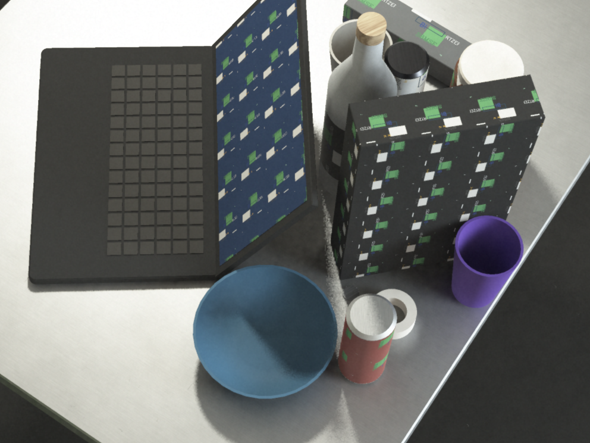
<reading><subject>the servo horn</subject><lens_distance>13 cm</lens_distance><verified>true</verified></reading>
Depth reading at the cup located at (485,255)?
150 cm.
